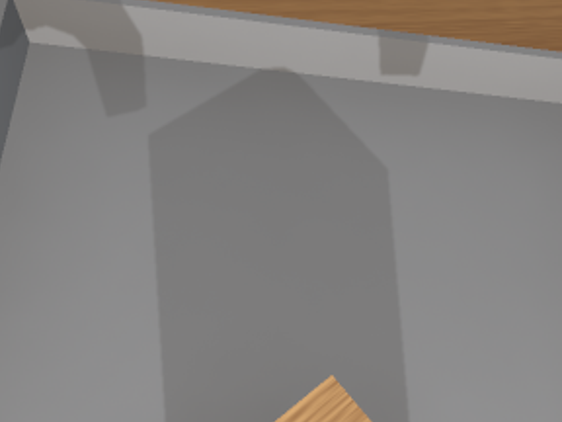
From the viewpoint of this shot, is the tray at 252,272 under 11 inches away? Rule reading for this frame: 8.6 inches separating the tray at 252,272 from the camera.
yes
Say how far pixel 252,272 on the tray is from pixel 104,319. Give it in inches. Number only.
1.9
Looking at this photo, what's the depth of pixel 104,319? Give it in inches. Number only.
8.2
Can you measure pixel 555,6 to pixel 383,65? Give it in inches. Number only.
3.7
